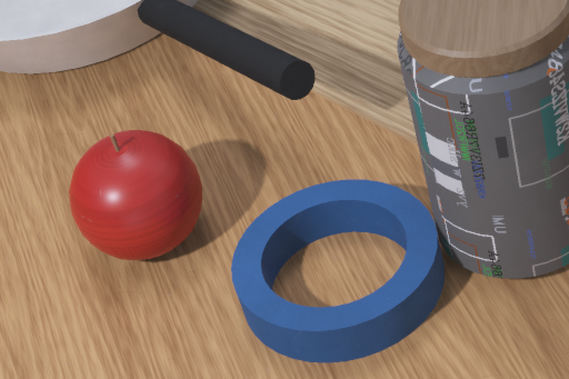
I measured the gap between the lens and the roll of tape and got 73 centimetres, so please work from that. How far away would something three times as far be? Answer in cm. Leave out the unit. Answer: 219
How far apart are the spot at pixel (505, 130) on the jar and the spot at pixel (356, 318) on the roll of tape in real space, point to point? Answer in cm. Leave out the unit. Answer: 11.9
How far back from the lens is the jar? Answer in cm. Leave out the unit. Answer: 68.3
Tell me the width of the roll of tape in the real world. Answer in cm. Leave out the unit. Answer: 10.3
